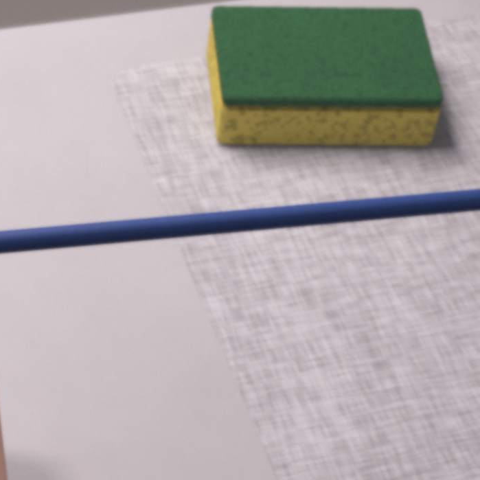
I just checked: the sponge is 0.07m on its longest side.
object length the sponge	0.07m
